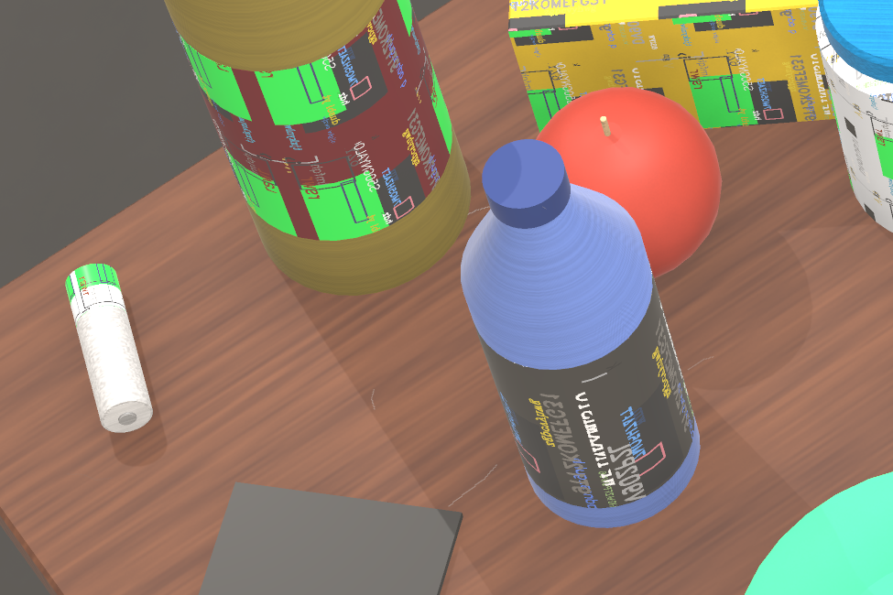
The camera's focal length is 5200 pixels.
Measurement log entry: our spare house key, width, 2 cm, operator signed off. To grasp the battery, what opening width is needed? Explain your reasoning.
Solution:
Distance from the camera ≈ 206.1 cm
Edges: (84, 354), (134, 341)
Size in pixels = sqrt((134 - 84)^2 + (354 - 341)^2) = 52 px
Real size = distance from the camera * size in pixels / focal length = 206.1 * 52 / 5200 = 2.1 cm
